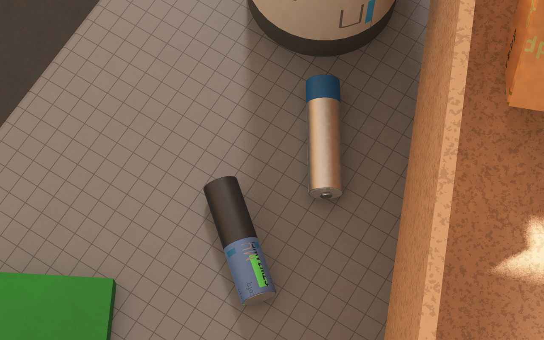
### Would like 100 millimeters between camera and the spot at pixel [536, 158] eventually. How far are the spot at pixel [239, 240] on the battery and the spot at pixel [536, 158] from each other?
128 millimeters

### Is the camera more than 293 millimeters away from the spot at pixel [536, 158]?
yes

